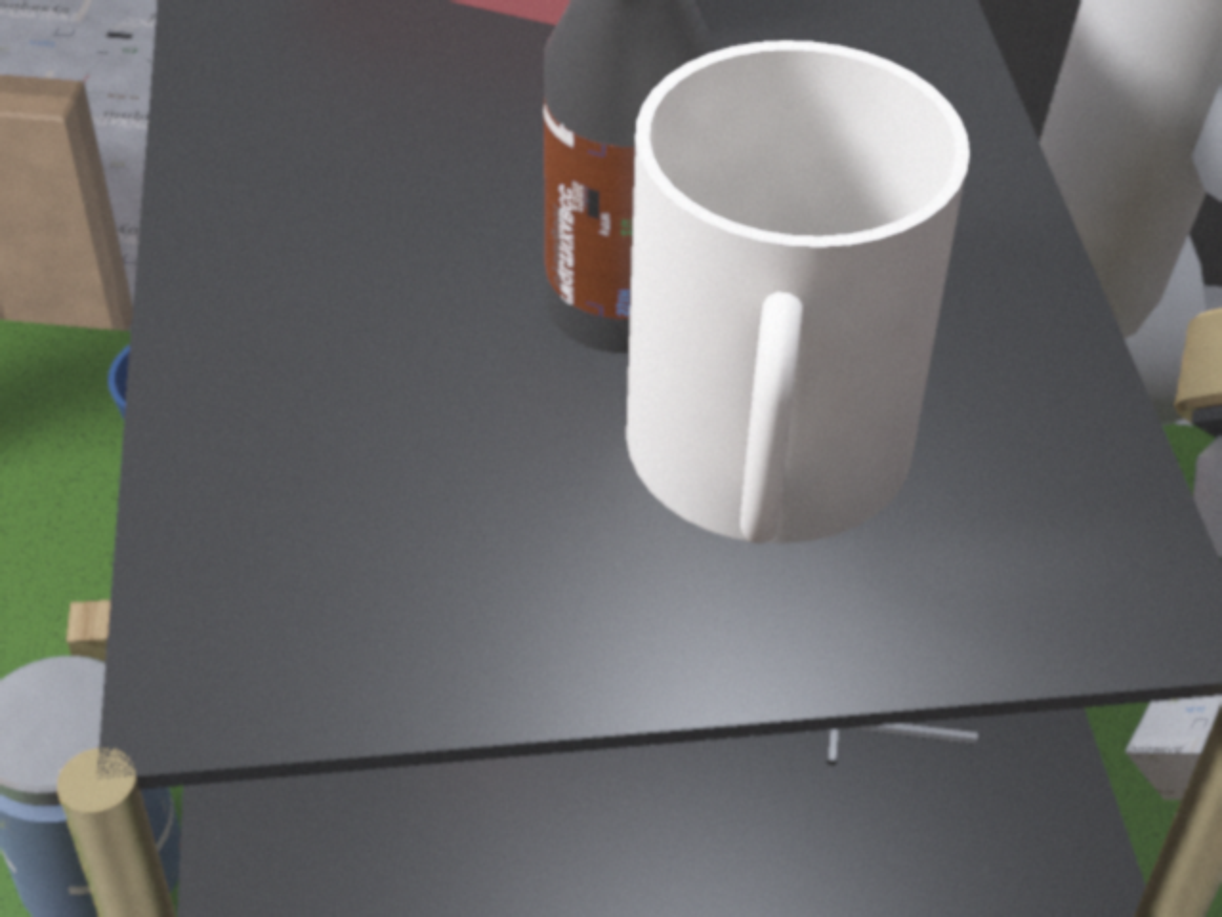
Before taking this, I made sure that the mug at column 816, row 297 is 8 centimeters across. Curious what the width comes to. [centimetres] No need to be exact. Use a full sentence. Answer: Measured across, the mug at column 816, row 297 comes to 8 centimeters.
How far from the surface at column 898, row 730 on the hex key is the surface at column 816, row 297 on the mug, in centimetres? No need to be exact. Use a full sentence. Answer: The surface at column 816, row 297 on the mug and the surface at column 898, row 730 on the hex key are 23 centimeters apart.
